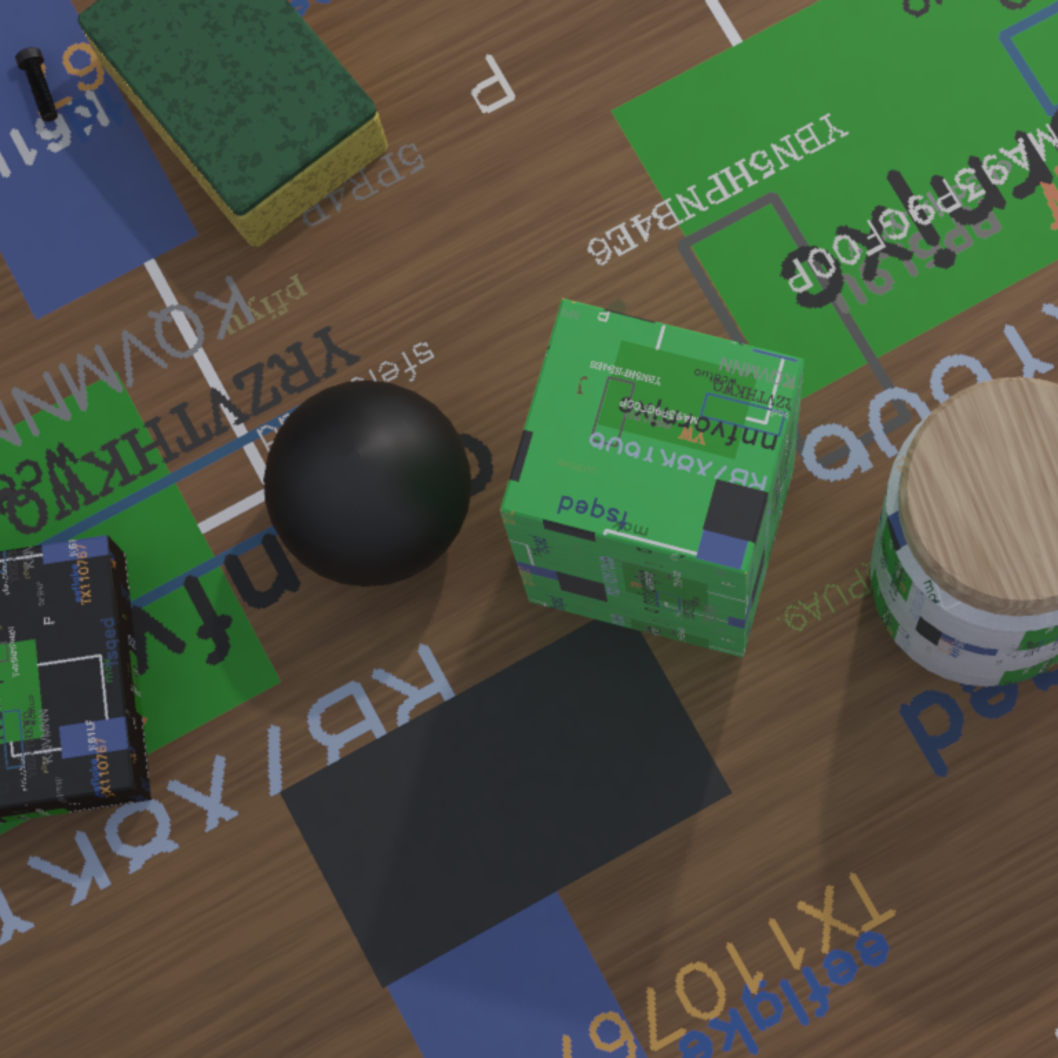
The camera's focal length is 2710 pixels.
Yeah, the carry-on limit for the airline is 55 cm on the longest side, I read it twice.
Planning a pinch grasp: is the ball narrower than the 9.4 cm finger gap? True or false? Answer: True.
